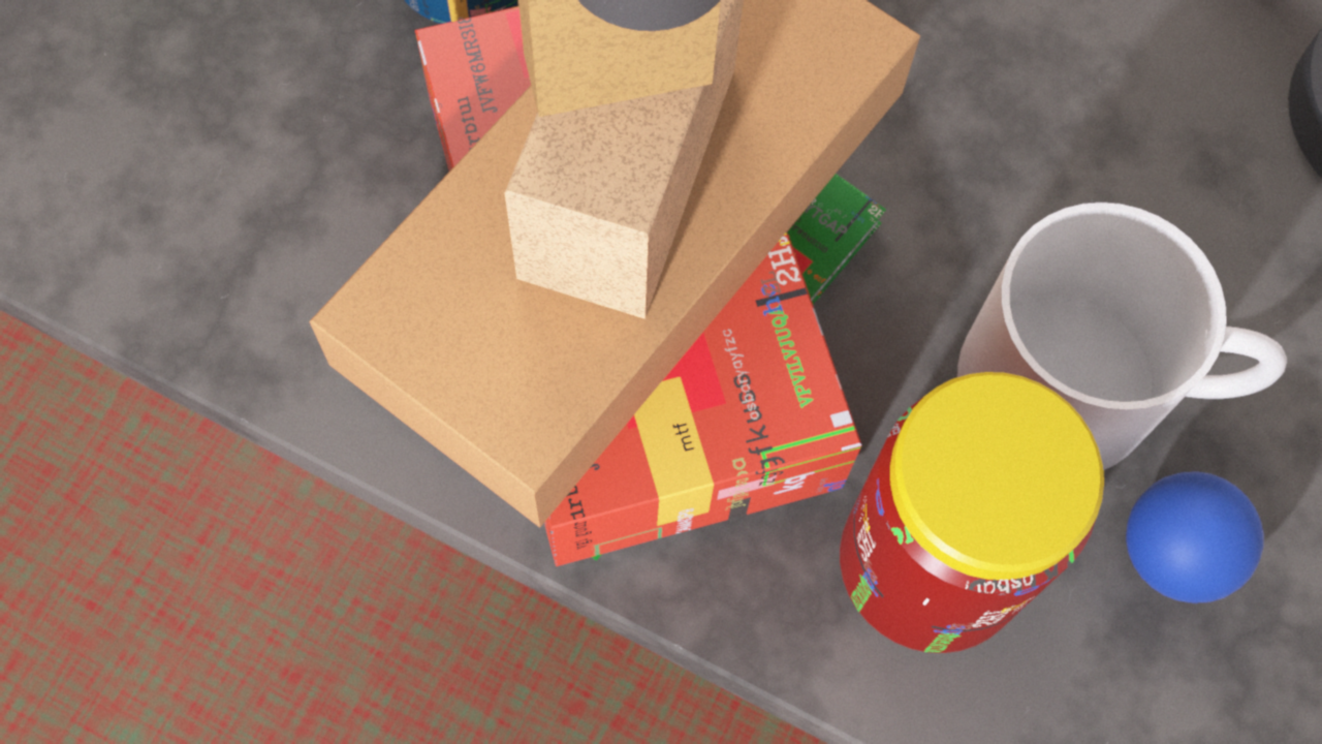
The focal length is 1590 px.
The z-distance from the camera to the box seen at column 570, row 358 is 58.3 cm.
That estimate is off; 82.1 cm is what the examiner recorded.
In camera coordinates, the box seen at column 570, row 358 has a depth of 82.1 cm.
